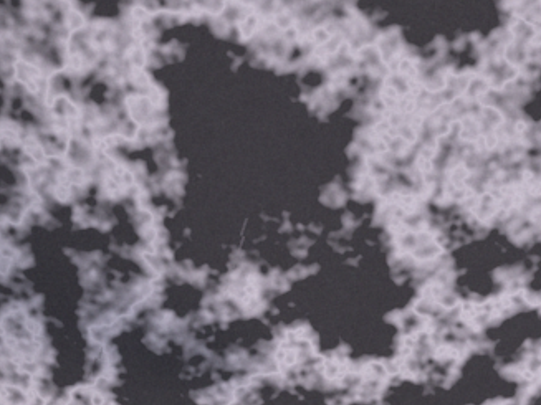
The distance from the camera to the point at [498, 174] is 14 centimetres.
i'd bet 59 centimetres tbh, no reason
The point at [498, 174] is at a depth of 14 centimetres.
